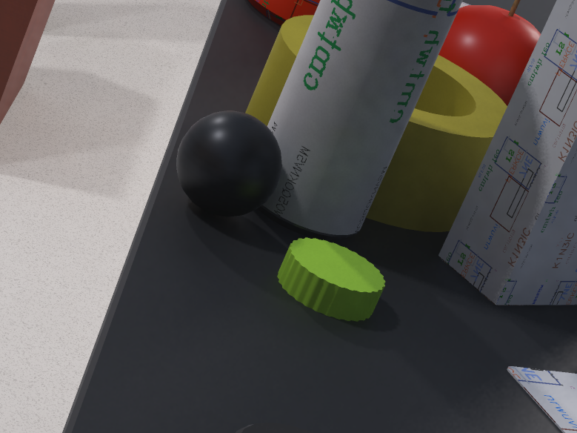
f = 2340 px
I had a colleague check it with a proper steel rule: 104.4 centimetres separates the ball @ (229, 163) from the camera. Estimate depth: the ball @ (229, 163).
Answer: 104.4 centimetres
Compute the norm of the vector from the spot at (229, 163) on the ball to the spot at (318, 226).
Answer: 6.5 centimetres
